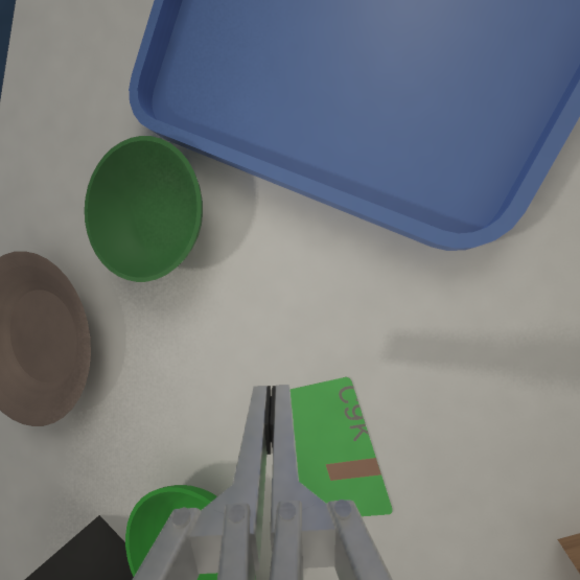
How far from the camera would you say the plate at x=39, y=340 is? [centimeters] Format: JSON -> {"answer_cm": 25}
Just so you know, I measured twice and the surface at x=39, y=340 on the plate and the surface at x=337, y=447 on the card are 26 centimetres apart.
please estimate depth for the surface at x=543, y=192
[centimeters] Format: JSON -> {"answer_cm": 14.6}
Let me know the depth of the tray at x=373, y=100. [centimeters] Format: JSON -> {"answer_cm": 16.4}
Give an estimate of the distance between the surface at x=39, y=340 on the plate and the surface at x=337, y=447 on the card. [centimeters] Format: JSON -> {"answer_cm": 26}
